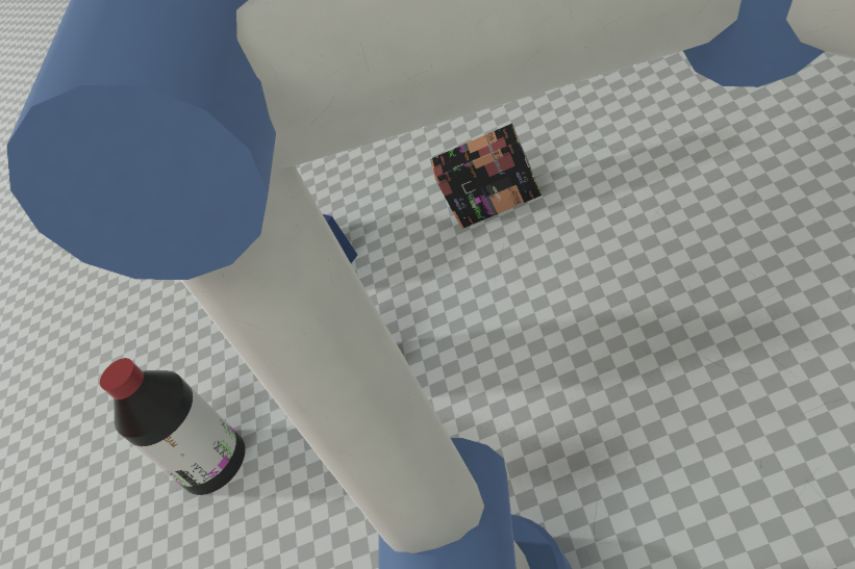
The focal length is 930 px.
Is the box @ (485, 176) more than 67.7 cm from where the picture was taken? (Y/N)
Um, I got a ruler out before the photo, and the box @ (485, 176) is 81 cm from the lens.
Y

